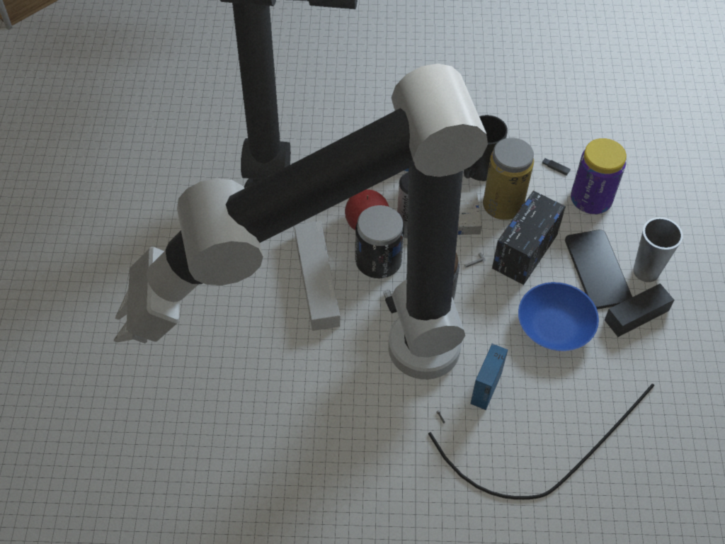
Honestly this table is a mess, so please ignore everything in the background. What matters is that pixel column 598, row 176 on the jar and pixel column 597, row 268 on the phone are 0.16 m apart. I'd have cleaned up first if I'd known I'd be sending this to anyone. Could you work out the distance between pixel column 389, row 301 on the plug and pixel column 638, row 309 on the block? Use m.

About 0.41 m.

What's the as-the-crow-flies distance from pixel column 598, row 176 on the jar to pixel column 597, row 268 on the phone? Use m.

0.16 m.

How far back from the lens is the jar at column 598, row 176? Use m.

About 1.76 m.

